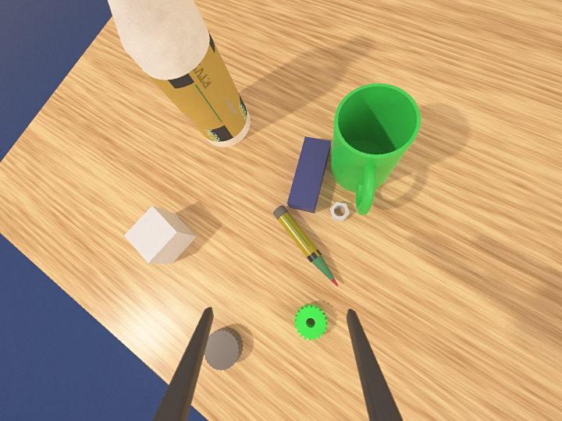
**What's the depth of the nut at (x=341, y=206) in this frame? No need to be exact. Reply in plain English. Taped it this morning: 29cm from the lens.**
From what you told me, 29cm.

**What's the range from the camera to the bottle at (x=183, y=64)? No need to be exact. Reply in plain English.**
The camera is 21cm from the bottle at (x=183, y=64).

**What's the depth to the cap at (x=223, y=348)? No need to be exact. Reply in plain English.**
It's 27cm away.

